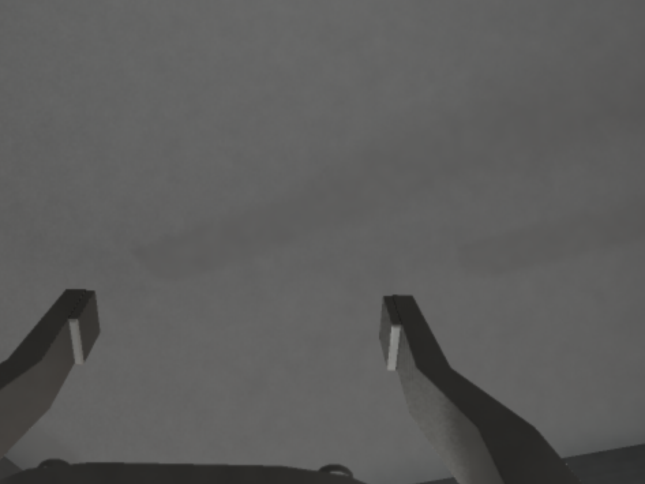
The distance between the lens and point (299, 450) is 0.219 m.
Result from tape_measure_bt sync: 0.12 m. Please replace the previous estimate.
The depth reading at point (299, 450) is 0.12 m.
